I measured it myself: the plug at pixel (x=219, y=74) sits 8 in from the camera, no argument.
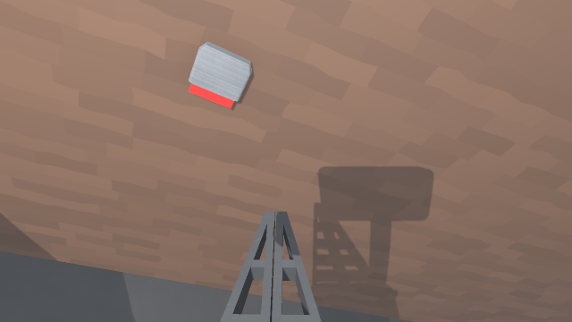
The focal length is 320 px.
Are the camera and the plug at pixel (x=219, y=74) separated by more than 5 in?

yes

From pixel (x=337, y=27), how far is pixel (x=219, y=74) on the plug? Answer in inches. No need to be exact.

3

